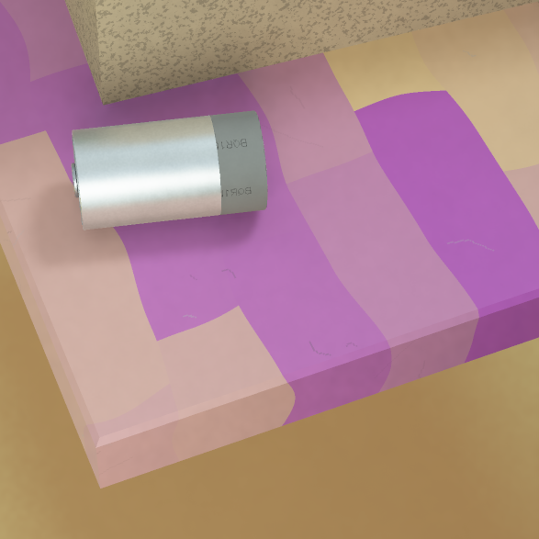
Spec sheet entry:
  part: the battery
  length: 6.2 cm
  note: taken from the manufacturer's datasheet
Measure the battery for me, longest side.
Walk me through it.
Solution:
Physical span ≈ 6.2 cm (your figure)
No estimate is needed, so the answer is 6.2 cm.
